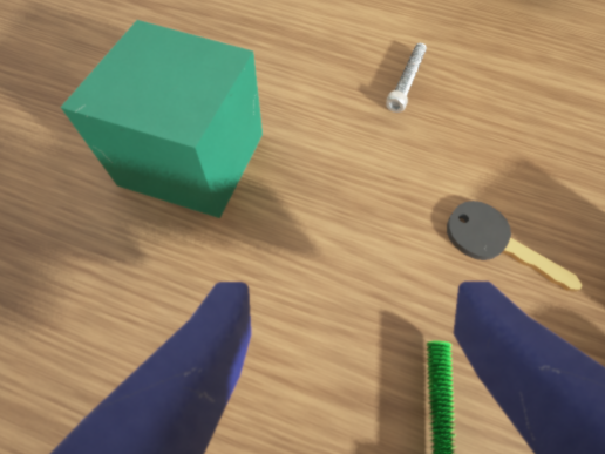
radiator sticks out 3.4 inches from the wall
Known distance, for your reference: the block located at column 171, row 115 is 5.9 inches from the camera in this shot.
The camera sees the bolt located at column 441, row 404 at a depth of 5.8 inches.
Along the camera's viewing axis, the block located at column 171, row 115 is 5.9 inches out.
